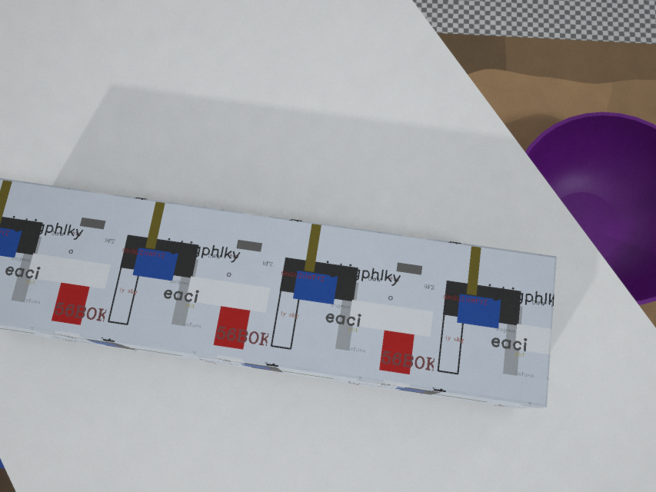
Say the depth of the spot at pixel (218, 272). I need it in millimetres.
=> 211 mm
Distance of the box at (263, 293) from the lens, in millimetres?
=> 209 mm
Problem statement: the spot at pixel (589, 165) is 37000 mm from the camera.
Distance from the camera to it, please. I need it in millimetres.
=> I think there's been a mix-up: it looks like 558 mm, not 37000 mm.
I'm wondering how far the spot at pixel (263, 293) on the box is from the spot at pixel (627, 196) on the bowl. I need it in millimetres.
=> 444 mm
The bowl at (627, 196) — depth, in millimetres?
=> 556 mm
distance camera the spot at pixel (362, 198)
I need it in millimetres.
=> 256 mm
